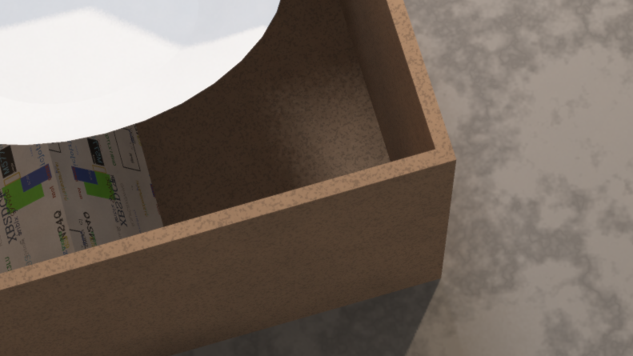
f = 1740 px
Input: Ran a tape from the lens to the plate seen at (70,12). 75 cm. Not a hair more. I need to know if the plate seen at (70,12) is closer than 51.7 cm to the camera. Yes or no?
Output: no
